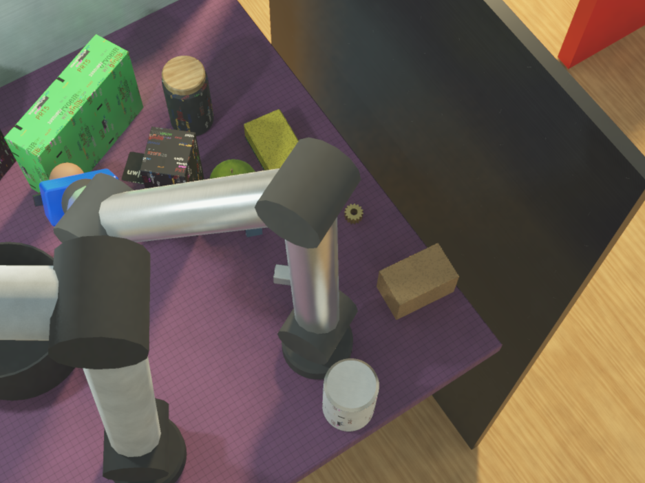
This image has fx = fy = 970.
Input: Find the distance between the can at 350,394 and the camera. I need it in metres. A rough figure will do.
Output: About 1.28 metres
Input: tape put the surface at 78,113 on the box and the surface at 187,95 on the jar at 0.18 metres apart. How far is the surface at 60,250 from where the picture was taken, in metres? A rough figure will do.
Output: About 0.9 metres
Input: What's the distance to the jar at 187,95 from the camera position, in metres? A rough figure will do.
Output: About 1.6 metres
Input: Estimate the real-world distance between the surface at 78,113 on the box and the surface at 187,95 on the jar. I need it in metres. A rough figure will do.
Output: 0.18 metres
